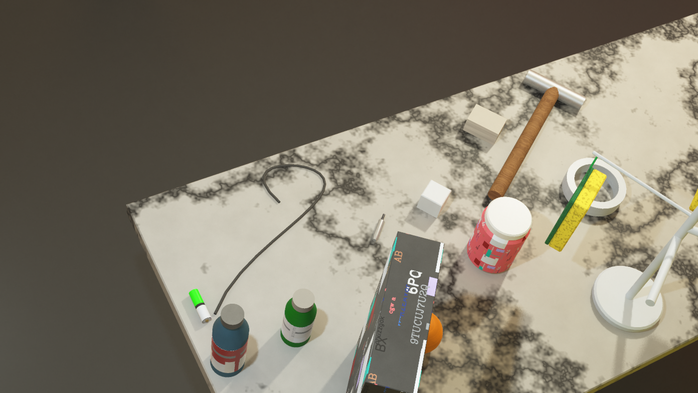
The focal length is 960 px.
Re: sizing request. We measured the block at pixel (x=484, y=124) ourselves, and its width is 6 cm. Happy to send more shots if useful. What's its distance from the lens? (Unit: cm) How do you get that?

Actual size = 6.0 cm (as stated)
Endpoints: (468, 116), (500, 132)
Size in pixels = √((500 - 468)² + (132 - 116)²) = 36 px
Distance from the camera = focal length × actual size / size in pixels = 960 × 6.0 / 36 = 160.0 cm
